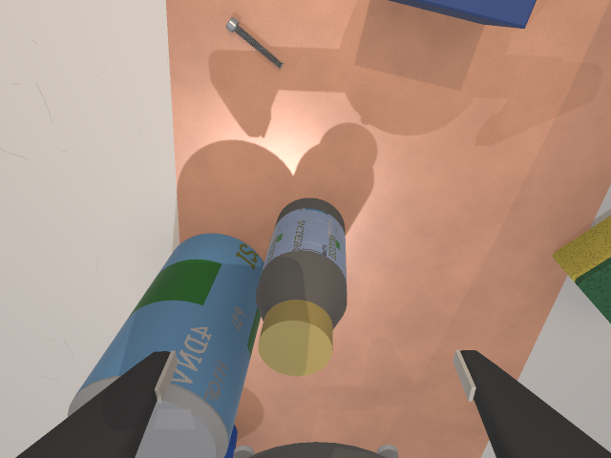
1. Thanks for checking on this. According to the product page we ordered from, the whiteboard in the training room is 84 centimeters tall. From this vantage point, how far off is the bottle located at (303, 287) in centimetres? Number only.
17.6
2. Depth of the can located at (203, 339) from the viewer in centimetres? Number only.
18.4
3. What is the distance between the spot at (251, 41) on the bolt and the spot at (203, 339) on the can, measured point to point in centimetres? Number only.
14.4
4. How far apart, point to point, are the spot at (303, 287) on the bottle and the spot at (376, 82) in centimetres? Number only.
11.4
